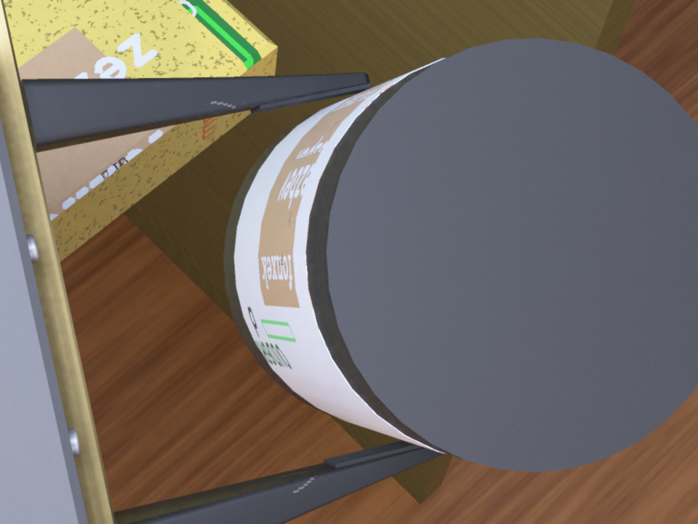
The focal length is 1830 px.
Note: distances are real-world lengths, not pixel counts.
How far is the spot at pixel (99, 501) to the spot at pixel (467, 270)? 0.09 m
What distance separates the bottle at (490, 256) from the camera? 0.281 m
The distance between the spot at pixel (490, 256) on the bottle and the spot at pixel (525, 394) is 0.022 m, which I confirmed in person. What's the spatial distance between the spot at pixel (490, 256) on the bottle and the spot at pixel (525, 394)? 0.022 m
